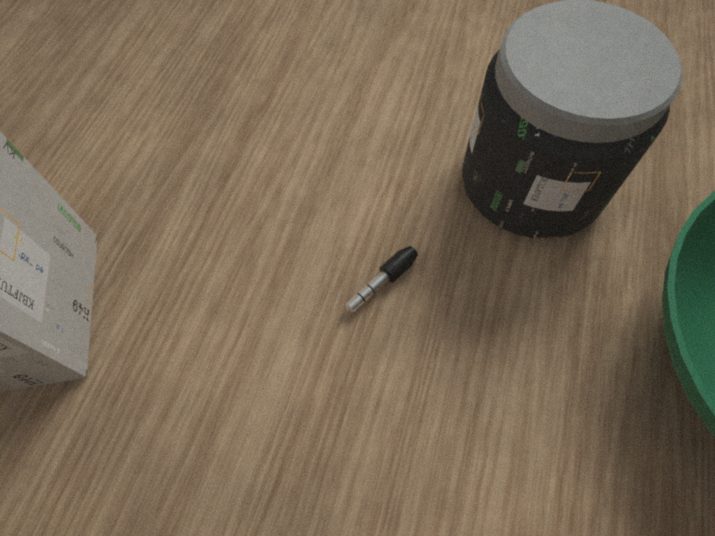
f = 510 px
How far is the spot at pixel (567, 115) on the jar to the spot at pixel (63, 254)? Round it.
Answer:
Approximately 26 cm.
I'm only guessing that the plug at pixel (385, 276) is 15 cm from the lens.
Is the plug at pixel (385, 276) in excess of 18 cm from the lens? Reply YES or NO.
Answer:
YES
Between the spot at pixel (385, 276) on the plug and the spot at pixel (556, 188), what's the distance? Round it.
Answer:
approx 10 cm
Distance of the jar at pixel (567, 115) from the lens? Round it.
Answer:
Roughly 22 cm.
